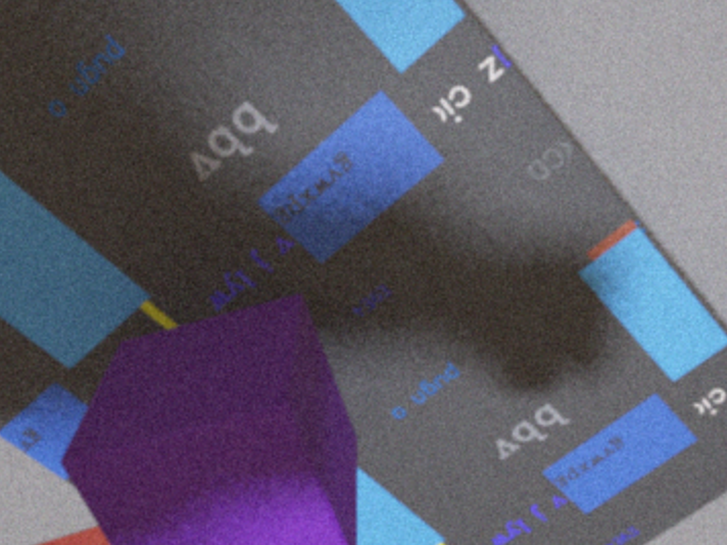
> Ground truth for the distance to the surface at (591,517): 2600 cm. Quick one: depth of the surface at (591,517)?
That 2600 cm doesn't fit this picture. I'd estimate 21.9 cm.
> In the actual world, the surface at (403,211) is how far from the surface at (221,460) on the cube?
6.6 cm
